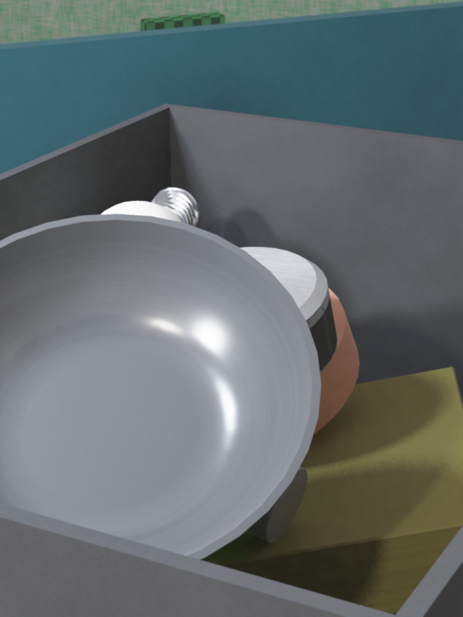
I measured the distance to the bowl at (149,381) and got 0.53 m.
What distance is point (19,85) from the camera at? approx. 1.15 m
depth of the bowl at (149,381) 0.53 m
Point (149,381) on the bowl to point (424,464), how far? approx. 0.12 m
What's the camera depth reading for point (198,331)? approx. 0.54 m
